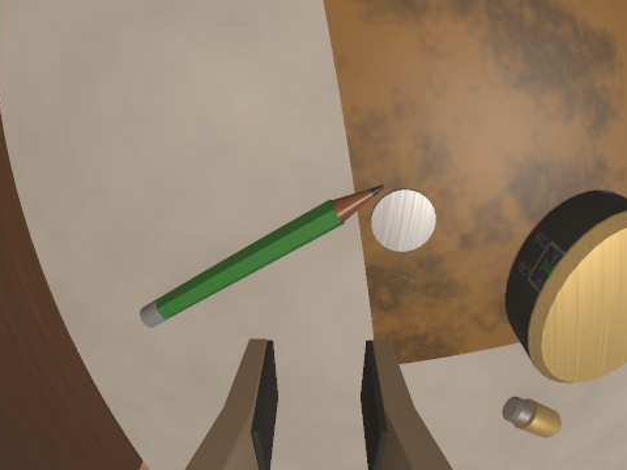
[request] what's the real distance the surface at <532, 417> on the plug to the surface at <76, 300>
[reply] I'd say 25.8 centimetres.
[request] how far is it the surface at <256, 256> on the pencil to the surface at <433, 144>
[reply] Roughly 7.9 centimetres.
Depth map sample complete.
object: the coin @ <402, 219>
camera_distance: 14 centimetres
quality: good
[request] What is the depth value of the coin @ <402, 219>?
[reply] No need to estimate: it's 14 centimetres.
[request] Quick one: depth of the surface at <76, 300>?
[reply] The depth is 17.1 centimetres.
